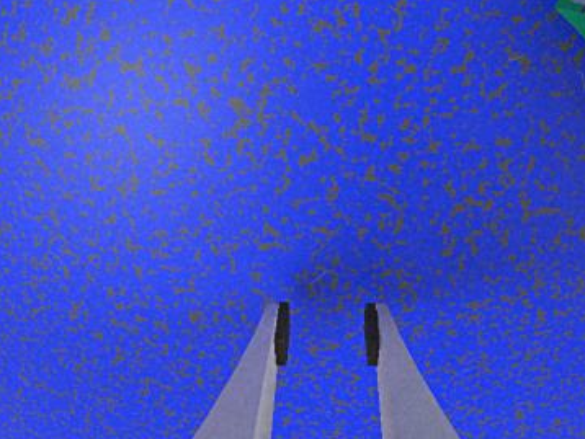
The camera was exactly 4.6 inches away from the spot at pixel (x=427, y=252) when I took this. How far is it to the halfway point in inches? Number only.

2.3

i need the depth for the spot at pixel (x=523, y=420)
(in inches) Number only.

5.7

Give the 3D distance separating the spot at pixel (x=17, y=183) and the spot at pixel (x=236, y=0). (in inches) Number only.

3

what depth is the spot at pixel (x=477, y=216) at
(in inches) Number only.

4.4

